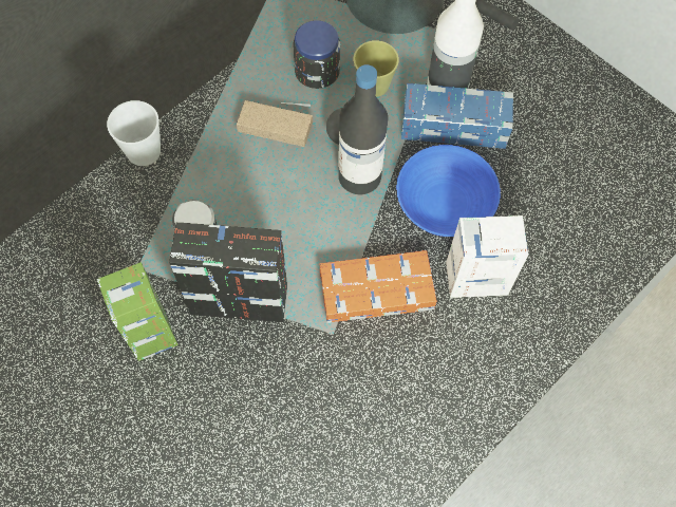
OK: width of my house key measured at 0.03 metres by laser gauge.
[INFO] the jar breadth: 0.08 metres
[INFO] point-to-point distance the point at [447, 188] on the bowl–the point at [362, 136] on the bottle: 0.24 metres
